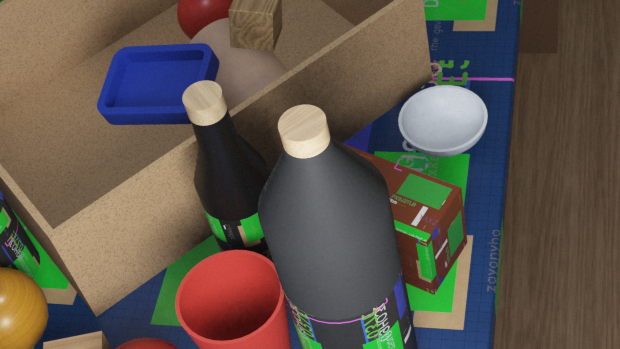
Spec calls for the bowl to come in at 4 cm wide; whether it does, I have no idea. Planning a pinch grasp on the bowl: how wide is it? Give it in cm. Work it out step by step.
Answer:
Depth ≈ 104.7 cm
Edge pixels: (398, 121), (486, 121)
Span in pixels = 486 − 398 = 88 px
Focal length ≈ 1120 px
Real span = depth × span in pixels ÷ focal length = 104.7 × 88 ÷ 1120 = 8.2 cm
